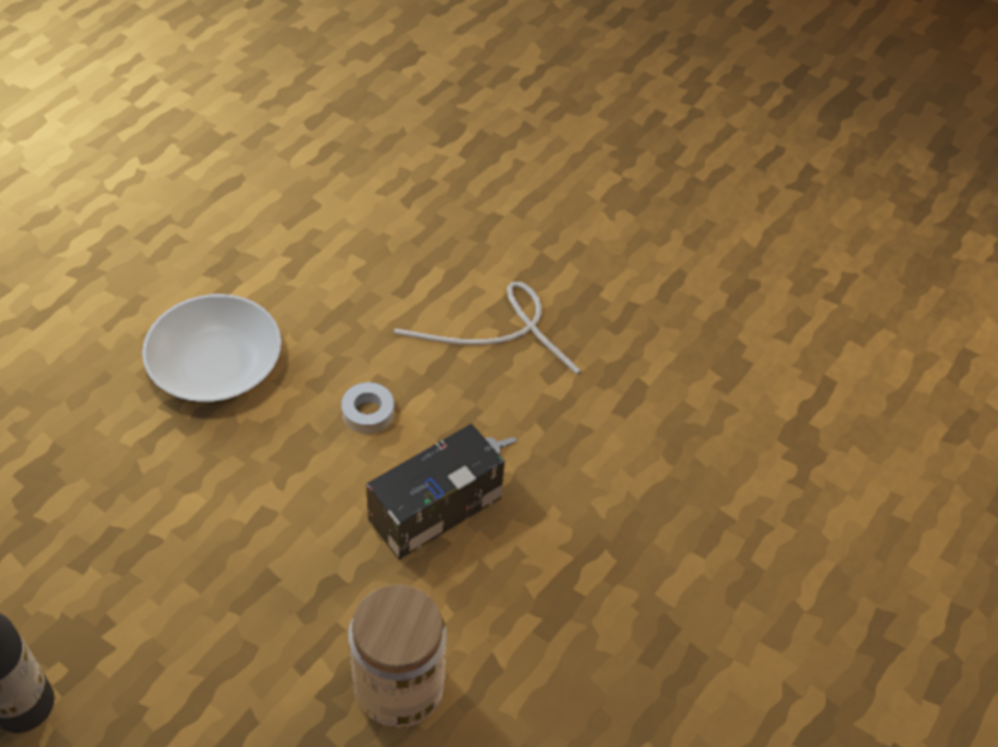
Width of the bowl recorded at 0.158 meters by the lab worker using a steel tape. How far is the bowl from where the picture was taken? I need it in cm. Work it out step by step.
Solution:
Physical size = 15.8 cm, as given
Edges: (144, 347), (280, 347)
Size in the image = 280 - 144 = 136 px
Focal length ≈ 1160 px
Distance from the camera = focal length * physical size / size in the image = 1160 * 15.8 / 136 = 134.8 cm
